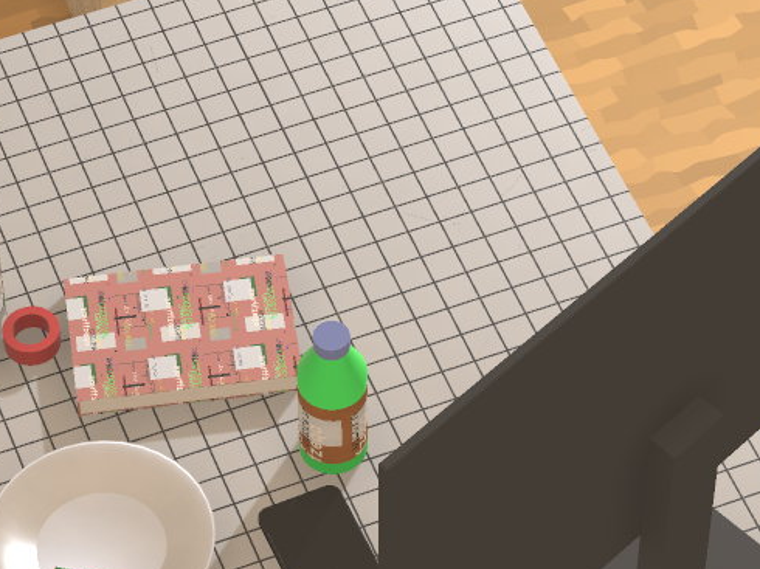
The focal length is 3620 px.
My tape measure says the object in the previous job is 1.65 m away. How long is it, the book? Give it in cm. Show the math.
Distance ~ 307.3 cm
Opposite edges: (72, 347), (294, 321)
Size in pixels = sqrt((294 - 72)**2 + (347 - 321)**2) = 224 px
Real size = distance * size in pixels / focal length = 307.3 * 224 / 3620 = 19.0 cm
